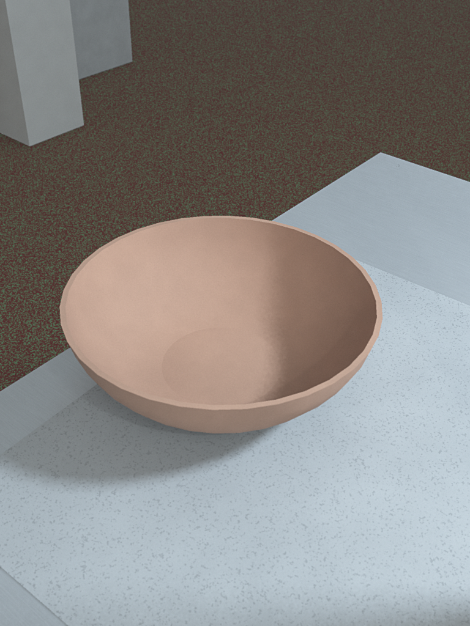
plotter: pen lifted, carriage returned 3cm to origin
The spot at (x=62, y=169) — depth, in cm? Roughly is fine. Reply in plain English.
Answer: About 199cm.
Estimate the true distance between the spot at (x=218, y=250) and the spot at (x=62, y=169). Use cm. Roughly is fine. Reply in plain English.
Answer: roughly 164cm
